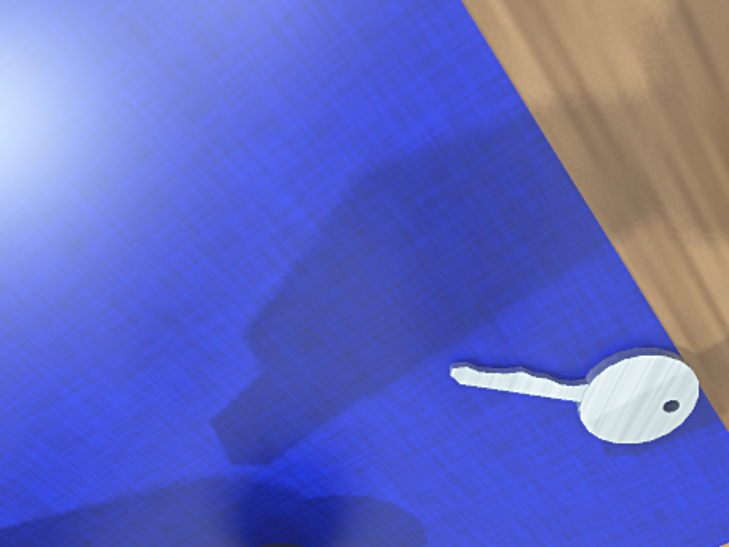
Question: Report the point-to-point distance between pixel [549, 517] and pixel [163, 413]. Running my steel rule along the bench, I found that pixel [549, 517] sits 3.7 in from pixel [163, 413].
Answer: 3.7 in

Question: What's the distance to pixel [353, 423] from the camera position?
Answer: About 5.6 in

